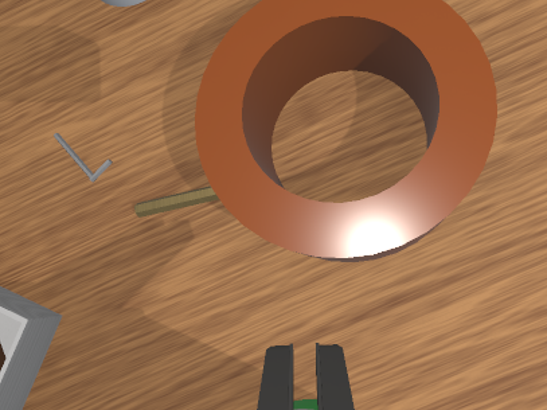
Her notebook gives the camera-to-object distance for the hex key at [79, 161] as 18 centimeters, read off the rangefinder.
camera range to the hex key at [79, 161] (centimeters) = 18
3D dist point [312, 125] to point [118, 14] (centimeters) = 10.2
